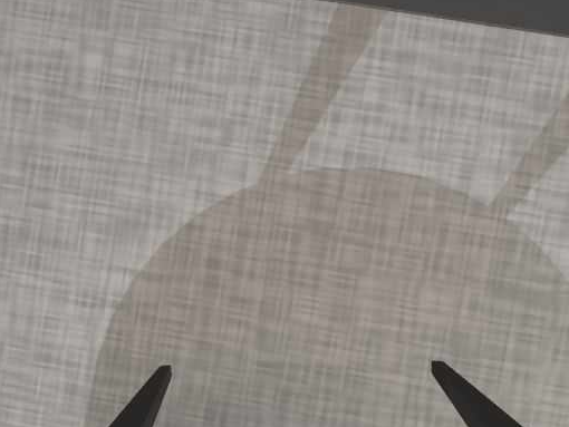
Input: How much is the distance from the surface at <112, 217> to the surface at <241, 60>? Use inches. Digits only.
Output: 2.9
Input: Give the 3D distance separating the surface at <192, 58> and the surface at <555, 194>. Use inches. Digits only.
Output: 5.5
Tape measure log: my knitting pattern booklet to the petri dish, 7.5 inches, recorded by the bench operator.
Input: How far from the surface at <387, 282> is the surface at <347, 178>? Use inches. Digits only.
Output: 1.6
